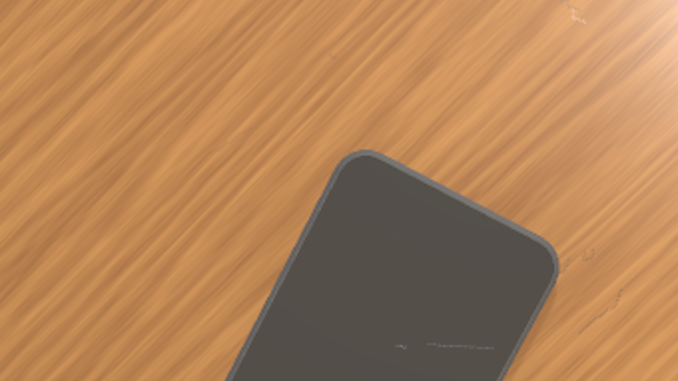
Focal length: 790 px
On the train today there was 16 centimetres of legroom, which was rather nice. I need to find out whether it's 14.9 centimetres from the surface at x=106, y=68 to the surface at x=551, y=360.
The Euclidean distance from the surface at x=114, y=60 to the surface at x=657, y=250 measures 18.3 centimetres.
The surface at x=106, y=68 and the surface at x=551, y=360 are 17 centimetres apart.
